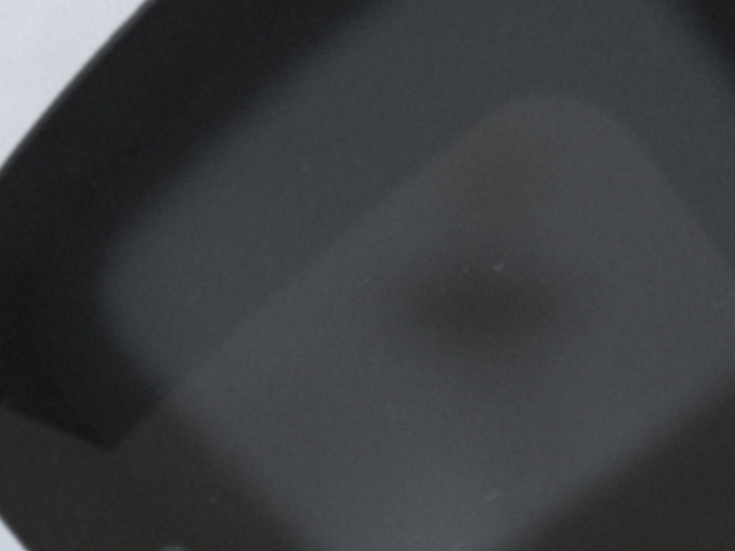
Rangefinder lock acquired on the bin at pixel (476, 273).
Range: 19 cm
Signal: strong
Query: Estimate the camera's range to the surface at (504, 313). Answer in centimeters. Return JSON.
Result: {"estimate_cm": 19}
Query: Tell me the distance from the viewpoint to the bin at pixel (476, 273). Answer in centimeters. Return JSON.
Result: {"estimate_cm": 19}
